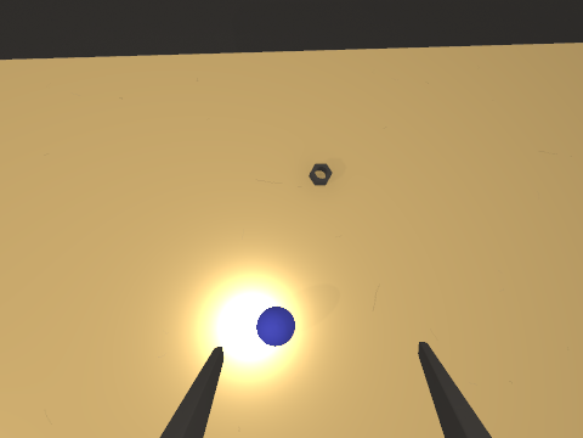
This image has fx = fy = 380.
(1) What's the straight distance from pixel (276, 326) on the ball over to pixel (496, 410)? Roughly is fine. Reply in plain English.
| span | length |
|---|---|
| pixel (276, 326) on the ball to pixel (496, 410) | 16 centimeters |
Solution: Pixel (276, 326) on the ball and pixel (496, 410) are 16 centimeters apart.
